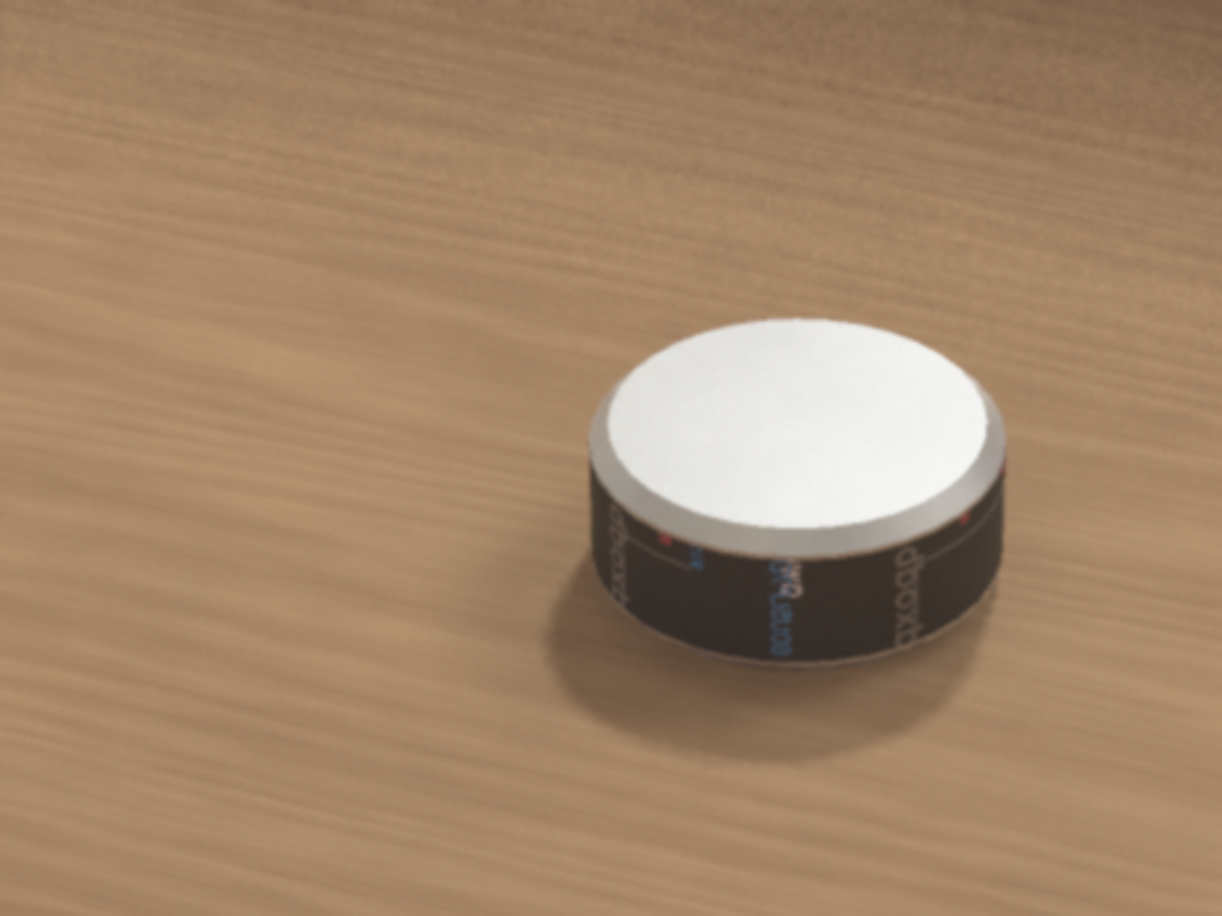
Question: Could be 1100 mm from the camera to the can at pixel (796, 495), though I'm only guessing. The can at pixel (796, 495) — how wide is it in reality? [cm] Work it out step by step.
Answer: Distance ≈ 116.1 cm
Opposite edges: (590, 495), (1004, 495)
Apparent size = 1004 − 590 = 414 px
Focal length ≈ 5740 px
Actual size = distance × apparent size / focal length = 116.1 × 414 / 5740 = 8.4 cm
